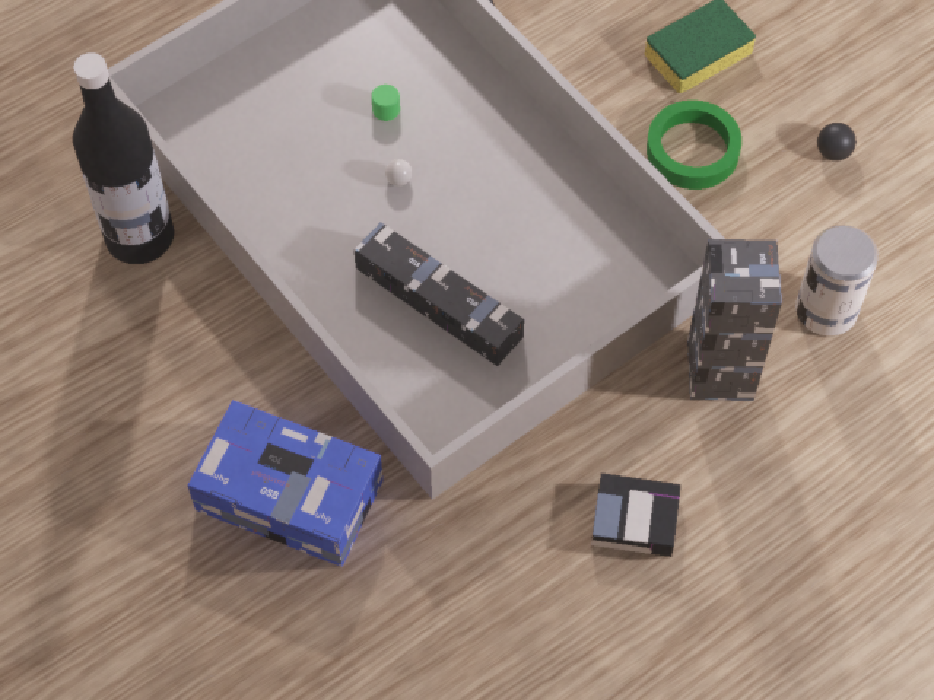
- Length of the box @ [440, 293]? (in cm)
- 20 centimeters
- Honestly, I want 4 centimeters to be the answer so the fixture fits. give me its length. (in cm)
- 20 centimeters
